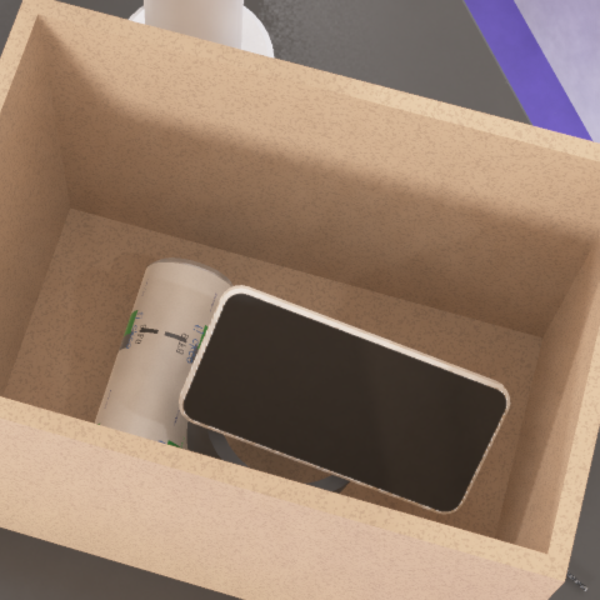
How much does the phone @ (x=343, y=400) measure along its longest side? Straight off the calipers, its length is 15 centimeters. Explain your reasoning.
True span = 15.0 cm (from the question)
So the length is 15.0 cm.
